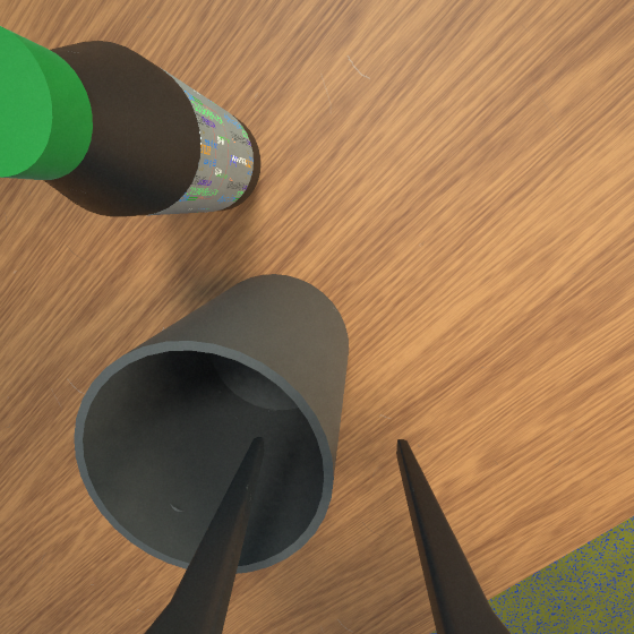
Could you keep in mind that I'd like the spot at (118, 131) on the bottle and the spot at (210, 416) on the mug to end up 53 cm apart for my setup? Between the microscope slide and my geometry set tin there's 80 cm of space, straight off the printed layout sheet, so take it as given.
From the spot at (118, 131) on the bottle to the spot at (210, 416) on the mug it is 15 cm.
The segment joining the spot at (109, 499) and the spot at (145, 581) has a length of 22 cm.
